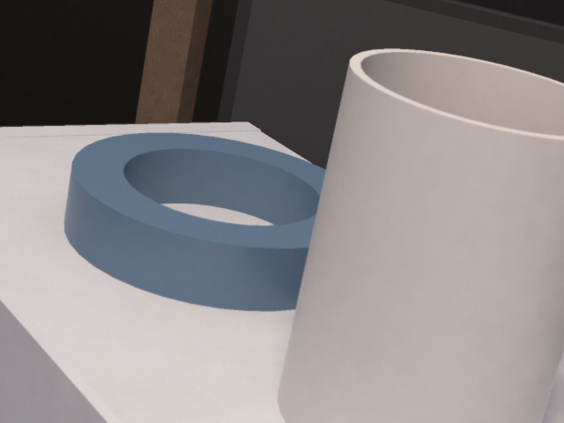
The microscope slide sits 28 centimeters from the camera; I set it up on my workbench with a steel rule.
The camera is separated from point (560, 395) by 38.6 centimeters.
